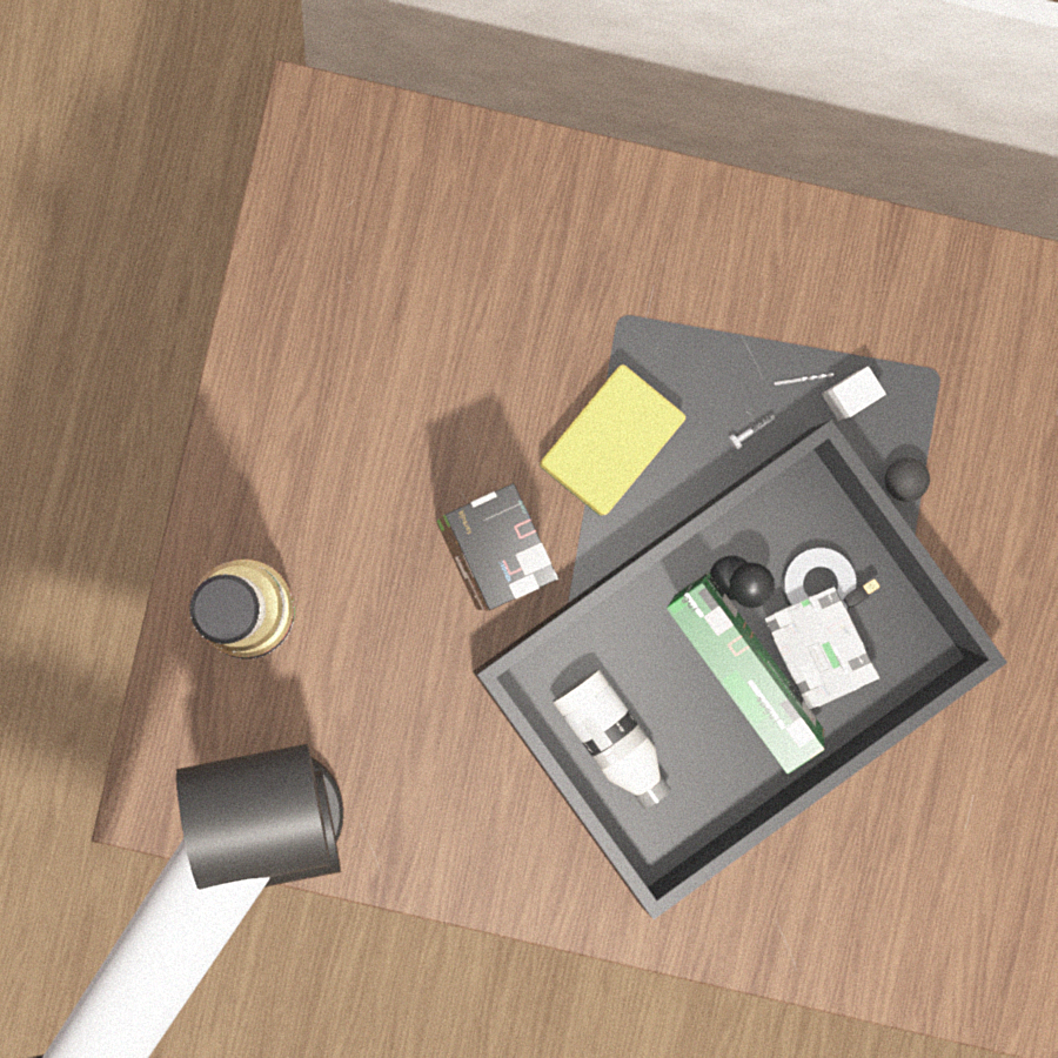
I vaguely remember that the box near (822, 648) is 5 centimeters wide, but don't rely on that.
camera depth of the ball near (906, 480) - 183 centimeters
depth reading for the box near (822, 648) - 181 centimeters
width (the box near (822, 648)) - 7 centimeters
